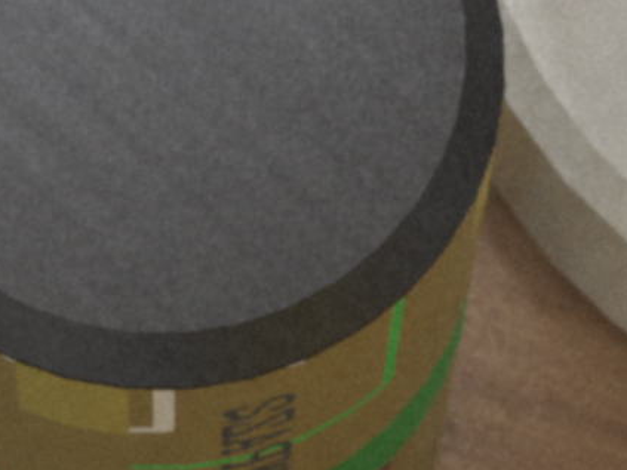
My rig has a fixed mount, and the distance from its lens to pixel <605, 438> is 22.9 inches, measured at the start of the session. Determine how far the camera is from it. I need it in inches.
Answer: Depth: 22.9 inches.
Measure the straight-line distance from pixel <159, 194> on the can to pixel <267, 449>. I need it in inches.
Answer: It comes to 1.4 inches.
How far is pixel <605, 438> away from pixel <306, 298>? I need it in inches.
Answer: 5.2 inches
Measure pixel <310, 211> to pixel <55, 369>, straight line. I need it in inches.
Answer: It comes to 1.1 inches.
